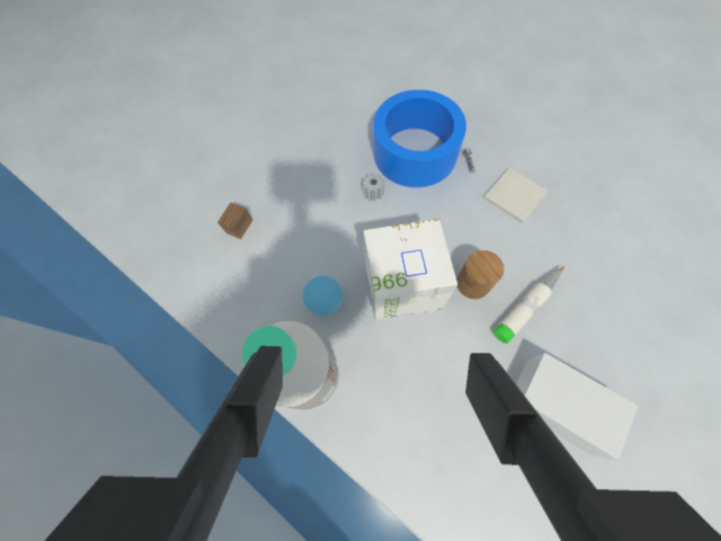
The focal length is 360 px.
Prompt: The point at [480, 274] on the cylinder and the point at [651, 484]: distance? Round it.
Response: approximately 22 cm

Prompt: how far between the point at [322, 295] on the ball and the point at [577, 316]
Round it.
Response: approximately 25 cm

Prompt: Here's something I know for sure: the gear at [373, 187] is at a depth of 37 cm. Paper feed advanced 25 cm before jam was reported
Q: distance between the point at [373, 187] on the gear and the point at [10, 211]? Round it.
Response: approximately 174 cm

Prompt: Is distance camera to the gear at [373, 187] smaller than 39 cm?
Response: yep

